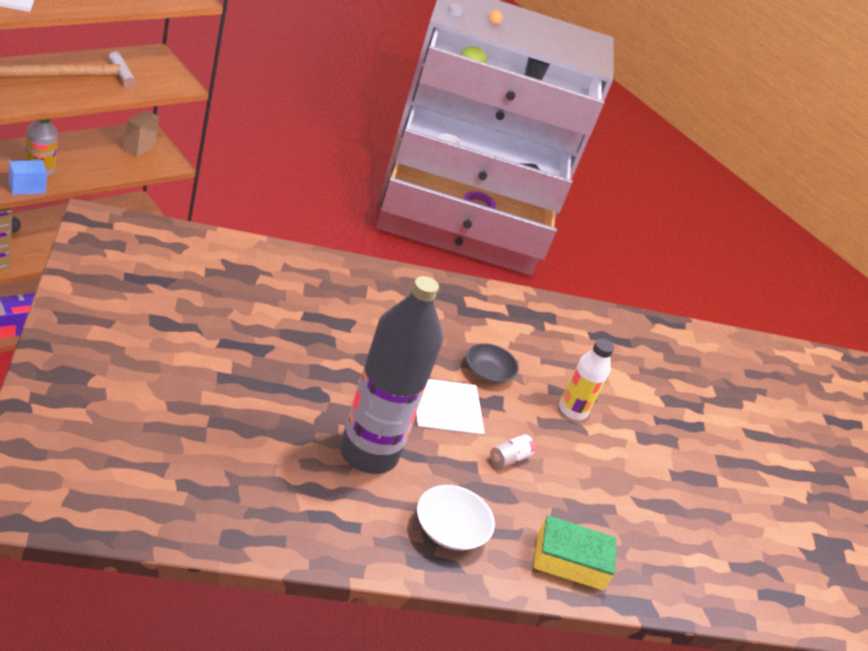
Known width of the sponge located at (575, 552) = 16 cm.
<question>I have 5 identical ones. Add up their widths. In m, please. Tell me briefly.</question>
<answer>It works out to 0.8 m.</answer>
